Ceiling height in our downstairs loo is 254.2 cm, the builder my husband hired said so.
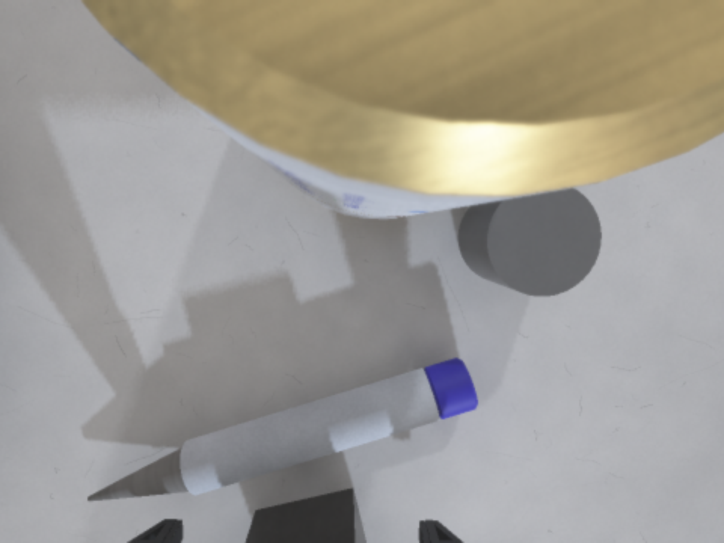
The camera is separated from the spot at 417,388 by 12.9 cm.
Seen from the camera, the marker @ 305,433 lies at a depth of 12.8 cm.
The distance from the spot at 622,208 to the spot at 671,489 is 9.7 cm.
